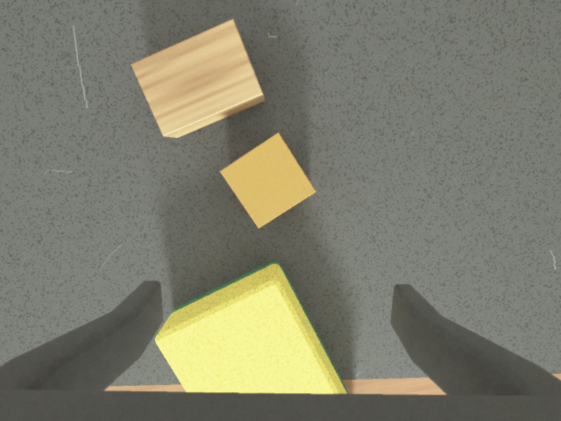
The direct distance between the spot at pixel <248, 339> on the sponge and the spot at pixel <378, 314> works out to 8 cm.
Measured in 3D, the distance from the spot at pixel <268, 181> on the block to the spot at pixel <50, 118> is 12.3 cm.
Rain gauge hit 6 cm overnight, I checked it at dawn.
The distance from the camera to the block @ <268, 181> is 15.8 cm.
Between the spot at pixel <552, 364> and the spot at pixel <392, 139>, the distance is 16.8 cm.
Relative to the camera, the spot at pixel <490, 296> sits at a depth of 20.2 cm.
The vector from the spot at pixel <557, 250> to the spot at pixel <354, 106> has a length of 14.1 cm.
